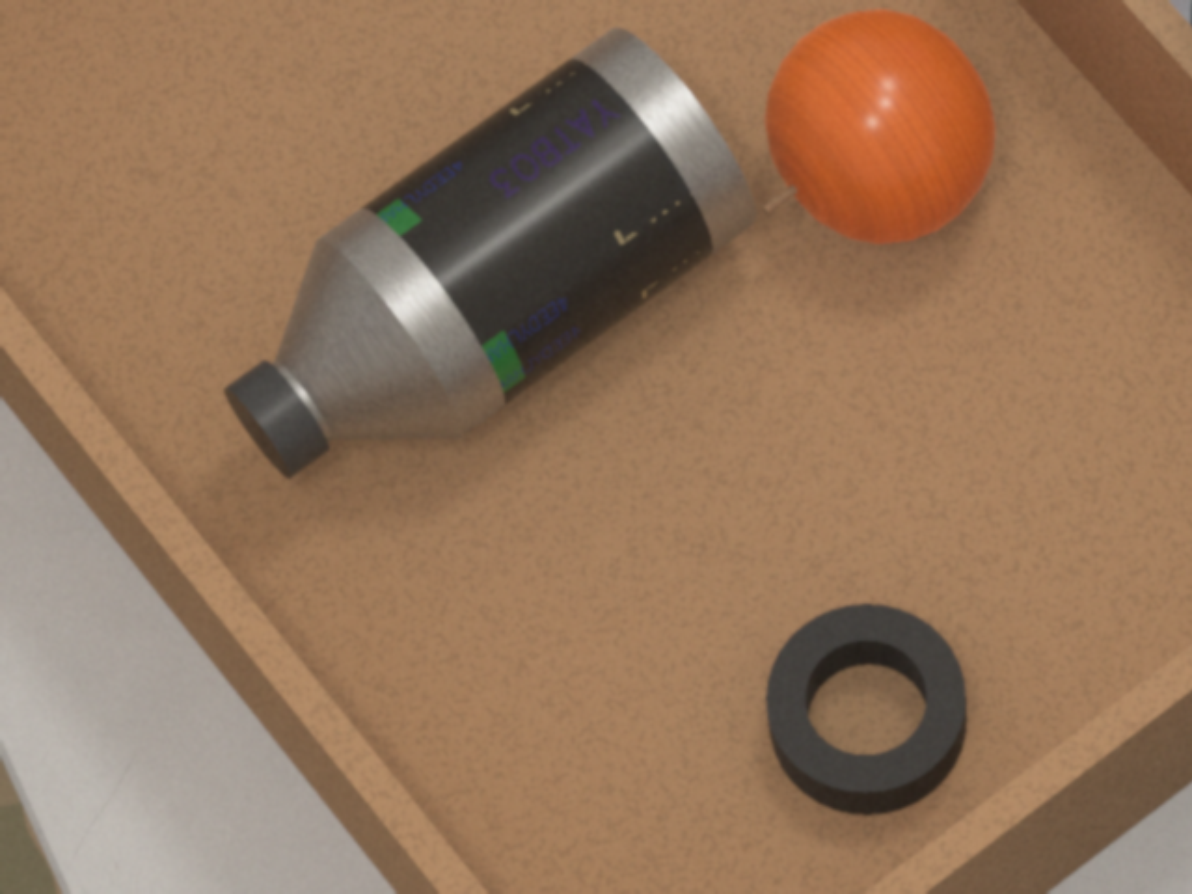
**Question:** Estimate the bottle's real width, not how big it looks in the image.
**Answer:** 0.2 ft

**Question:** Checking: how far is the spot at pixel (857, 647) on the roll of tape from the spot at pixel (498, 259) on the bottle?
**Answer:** 0.5 ft

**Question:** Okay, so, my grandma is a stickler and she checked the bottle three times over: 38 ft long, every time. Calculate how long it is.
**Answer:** I think there's been a mix-up: it looks like 0.5 ft, not 38 ft.

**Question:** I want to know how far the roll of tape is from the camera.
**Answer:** 5.3 ft

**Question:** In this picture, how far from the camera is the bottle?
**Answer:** 5.3 ft

